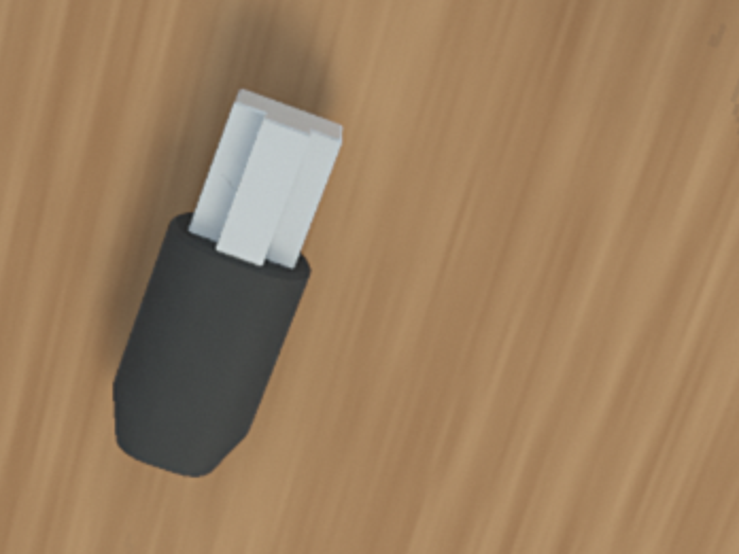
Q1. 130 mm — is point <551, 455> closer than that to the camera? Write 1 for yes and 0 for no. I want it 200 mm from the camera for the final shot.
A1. 0

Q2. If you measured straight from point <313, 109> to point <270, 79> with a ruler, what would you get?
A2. Roughly 6 mm.

